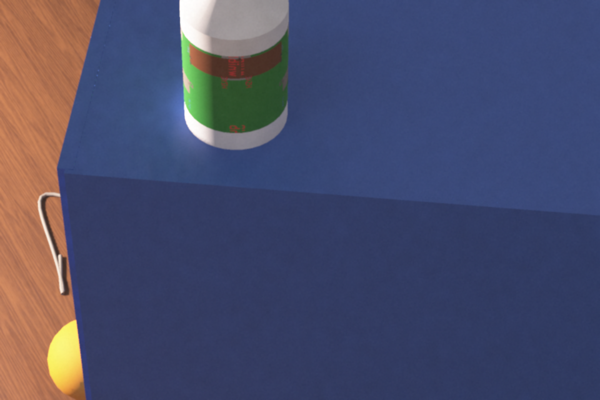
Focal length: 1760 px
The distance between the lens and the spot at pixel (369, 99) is 114.6 centimeters.
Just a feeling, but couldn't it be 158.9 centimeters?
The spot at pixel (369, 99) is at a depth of 114.6 centimeters.
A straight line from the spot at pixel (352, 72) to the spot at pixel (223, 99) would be 11.8 centimeters long.
